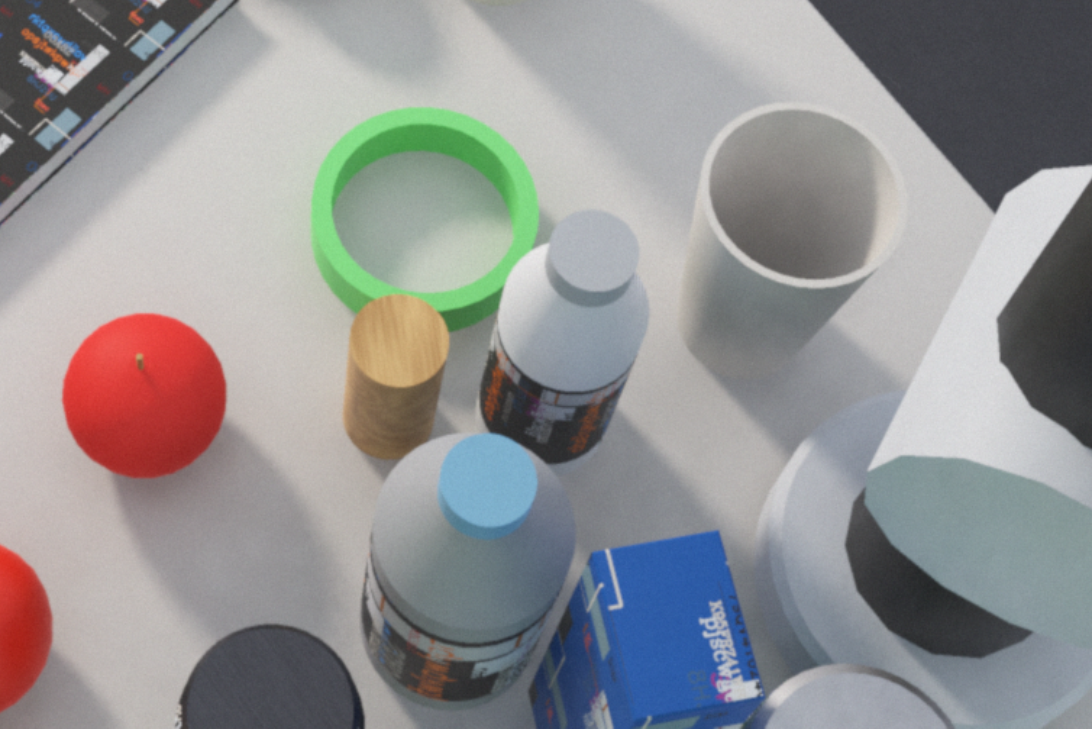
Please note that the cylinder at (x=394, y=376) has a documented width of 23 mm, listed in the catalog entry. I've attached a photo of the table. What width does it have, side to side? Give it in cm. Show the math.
True size ≈ 2.3 cm, as given
No estimate is needed, so the answer is 2.3 cm.
